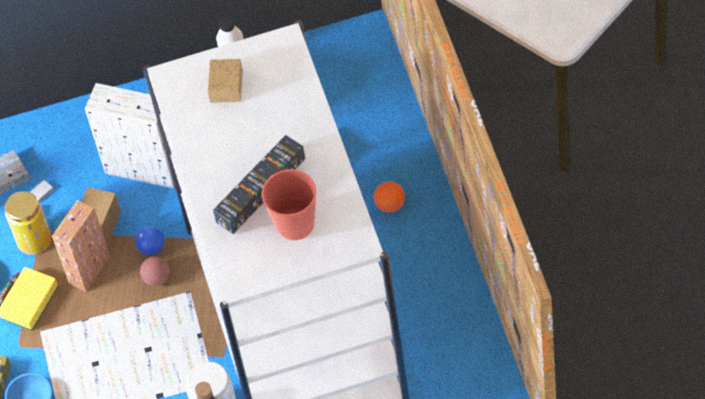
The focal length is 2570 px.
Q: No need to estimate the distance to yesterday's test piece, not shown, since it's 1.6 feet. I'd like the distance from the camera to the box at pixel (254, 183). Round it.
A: 14 feet
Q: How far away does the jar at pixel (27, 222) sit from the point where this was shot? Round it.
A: 16 feet
